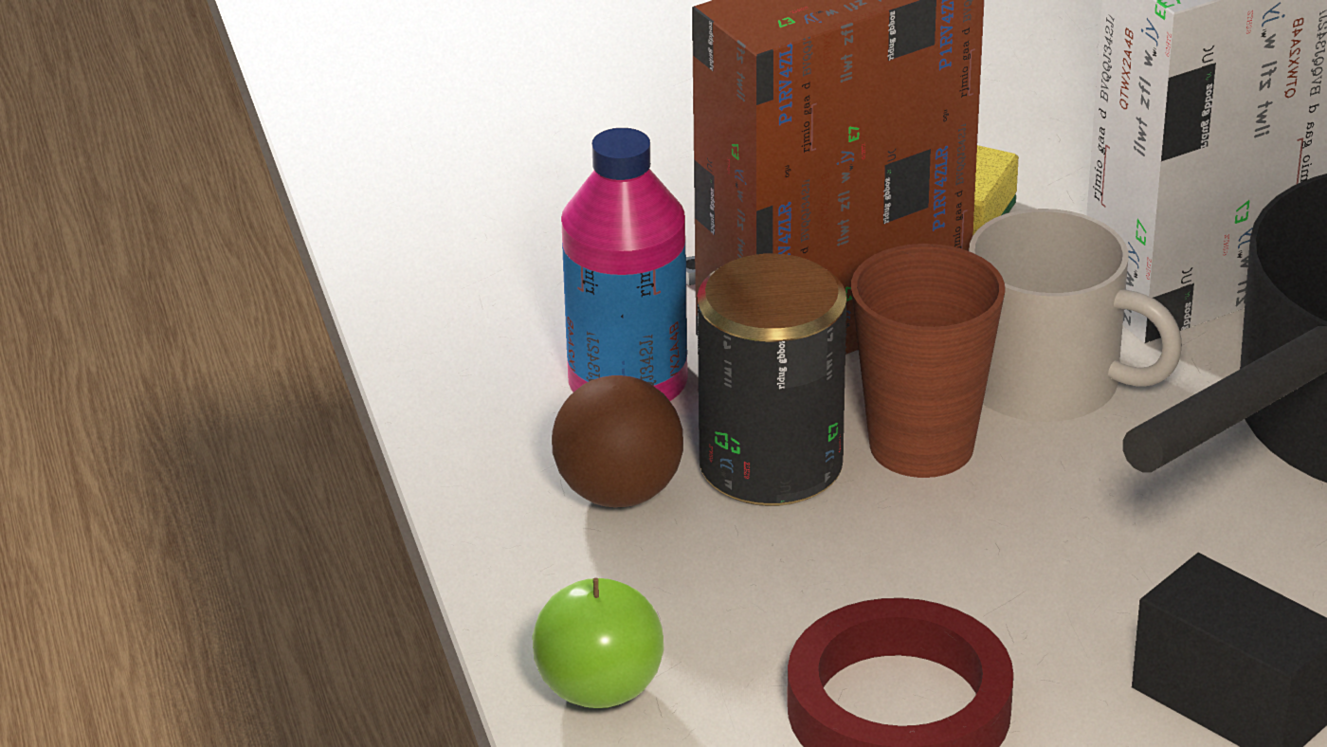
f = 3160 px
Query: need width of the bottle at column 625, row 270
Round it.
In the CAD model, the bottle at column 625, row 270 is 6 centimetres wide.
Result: 6 centimetres
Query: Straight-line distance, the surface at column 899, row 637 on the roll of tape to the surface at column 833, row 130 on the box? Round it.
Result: 26 centimetres
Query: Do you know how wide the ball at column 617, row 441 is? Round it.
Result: 6 centimetres
